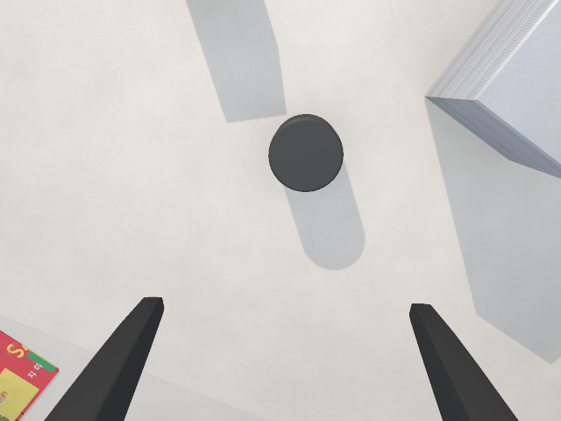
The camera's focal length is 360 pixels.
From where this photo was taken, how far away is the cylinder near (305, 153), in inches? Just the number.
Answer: 6.7
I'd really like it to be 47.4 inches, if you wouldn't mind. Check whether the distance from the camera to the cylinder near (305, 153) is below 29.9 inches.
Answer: Yep
